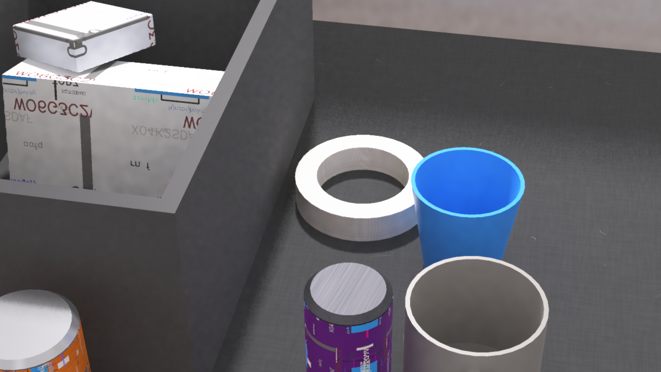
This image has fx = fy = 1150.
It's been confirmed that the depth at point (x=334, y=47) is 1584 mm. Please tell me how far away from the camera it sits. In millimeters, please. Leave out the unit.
1584
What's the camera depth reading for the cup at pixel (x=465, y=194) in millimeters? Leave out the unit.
1230
